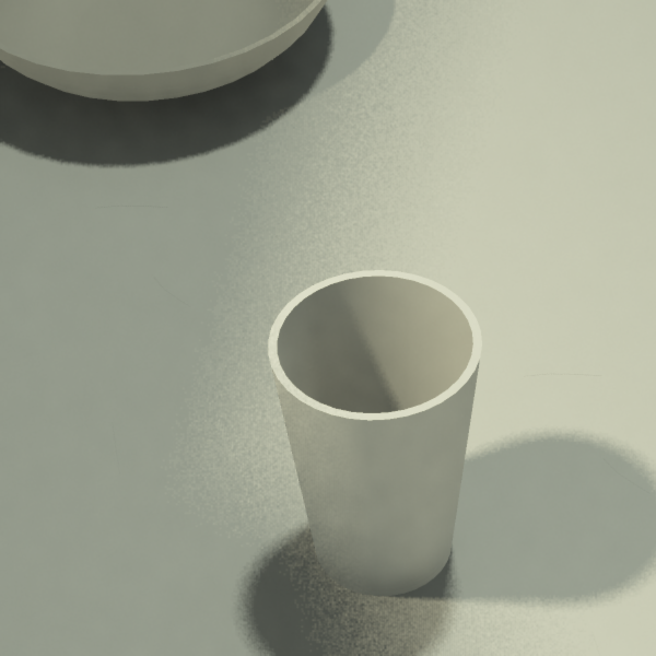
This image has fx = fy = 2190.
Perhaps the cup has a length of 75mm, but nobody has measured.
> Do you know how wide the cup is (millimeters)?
The physical width of the cup comes out to 64mm.
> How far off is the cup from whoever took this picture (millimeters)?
Along the camera's viewing axis, the cup is 723mm out.
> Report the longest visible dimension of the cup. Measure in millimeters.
The overall length of the cup works out to 117mm.
